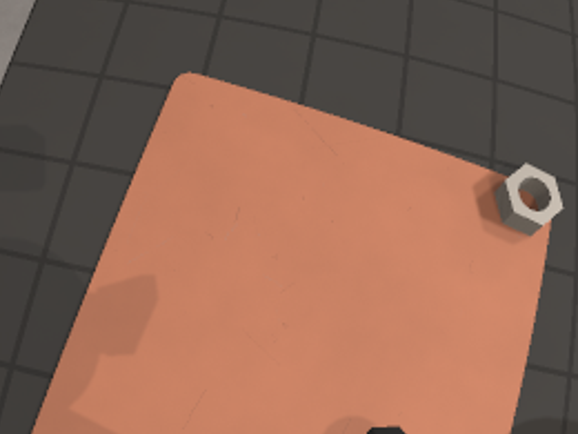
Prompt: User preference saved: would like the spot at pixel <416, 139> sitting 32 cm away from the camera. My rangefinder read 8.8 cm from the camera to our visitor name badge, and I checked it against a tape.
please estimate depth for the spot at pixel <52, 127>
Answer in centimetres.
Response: approx. 38.3 cm

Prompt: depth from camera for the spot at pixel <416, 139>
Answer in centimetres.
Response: approx. 40.8 cm

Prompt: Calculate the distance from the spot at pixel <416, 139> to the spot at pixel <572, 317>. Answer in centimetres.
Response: approx. 13.3 cm

